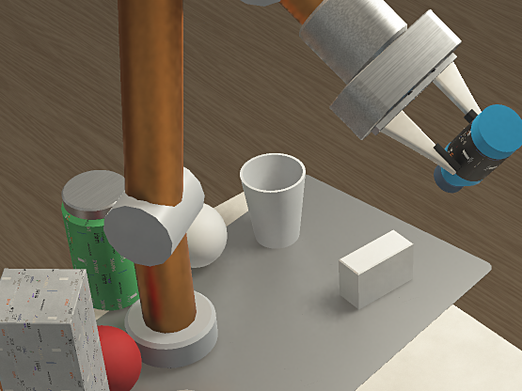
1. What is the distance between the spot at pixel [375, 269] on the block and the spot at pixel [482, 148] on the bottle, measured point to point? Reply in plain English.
The segment joining the spot at pixel [375, 269] on the block and the spot at pixel [482, 148] on the bottle has a length of 36.5 cm.
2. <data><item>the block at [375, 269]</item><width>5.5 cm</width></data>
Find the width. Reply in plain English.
The physical width of the block at [375, 269] comes out to 5.5 cm.
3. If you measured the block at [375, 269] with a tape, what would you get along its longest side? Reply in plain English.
The longest visible dimension of the block at [375, 269] is 8.6 cm.
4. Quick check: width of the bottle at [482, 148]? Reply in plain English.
The span of the bottle at [482, 148] from edge to edge is 4 cm.
